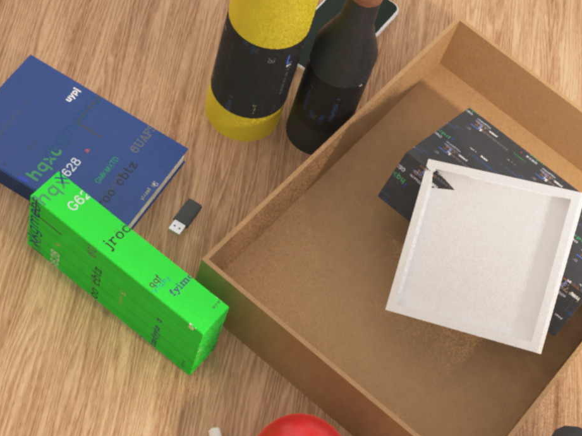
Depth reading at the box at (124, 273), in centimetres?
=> 114.8
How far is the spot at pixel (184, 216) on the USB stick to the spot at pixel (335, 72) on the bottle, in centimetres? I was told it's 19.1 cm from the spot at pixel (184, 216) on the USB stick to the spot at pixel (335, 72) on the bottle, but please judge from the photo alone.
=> 19.6
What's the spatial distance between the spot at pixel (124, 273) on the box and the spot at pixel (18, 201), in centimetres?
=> 16.8
